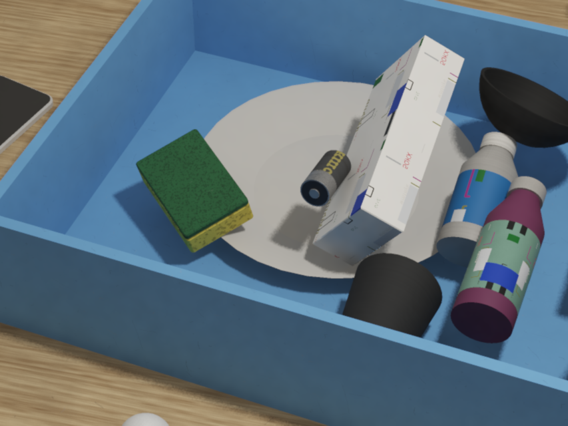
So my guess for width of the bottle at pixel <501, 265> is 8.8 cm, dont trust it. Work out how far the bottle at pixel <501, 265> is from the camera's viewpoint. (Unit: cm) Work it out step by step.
Physical size ≈ 4.7 cm
Edges: (475, 249), (533, 269)
Size in pixels = √((533 - 475)² + (269 - 249)²) = 61 px
Focal length ≈ 1460 px
Depth = focal length · physical size / size in pixels = 1460 · 4.7 / 61 = 112.5 cm
